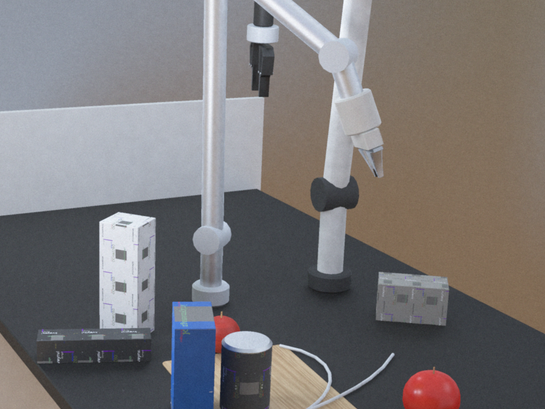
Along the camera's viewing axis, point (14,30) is 5.46 meters out.
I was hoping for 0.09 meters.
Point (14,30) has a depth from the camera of 5.46 meters.
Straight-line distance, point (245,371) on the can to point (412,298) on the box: 0.5 meters.
